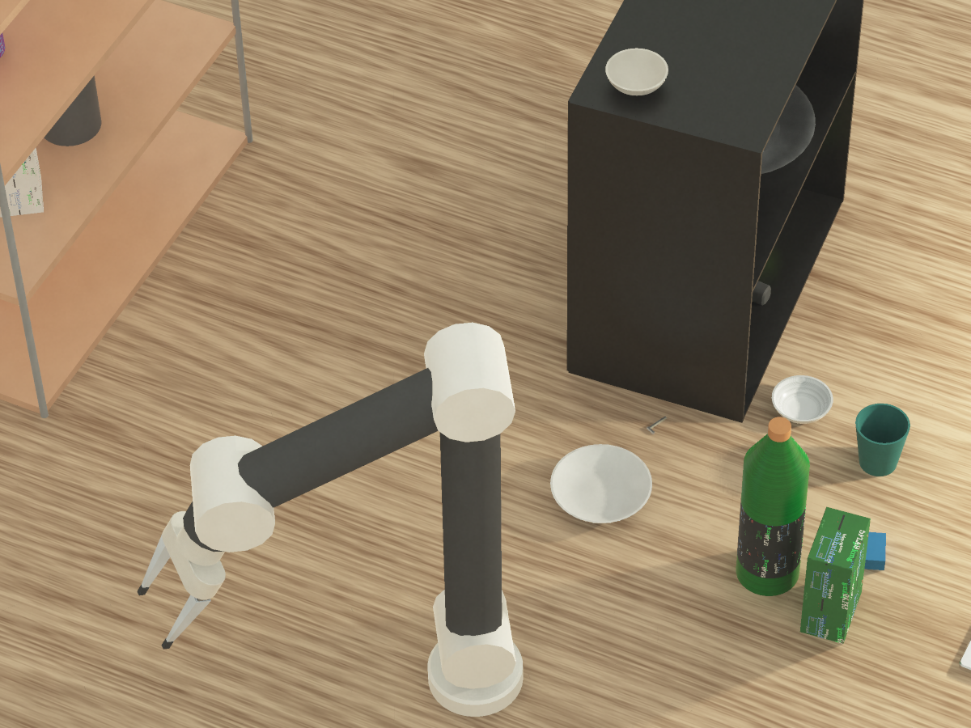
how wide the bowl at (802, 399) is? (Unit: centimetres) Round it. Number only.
9
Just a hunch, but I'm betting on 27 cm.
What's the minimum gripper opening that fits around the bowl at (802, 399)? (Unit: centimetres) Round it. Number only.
9
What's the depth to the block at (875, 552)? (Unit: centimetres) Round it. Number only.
423
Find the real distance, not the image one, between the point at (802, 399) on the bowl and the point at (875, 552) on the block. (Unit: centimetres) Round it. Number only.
31
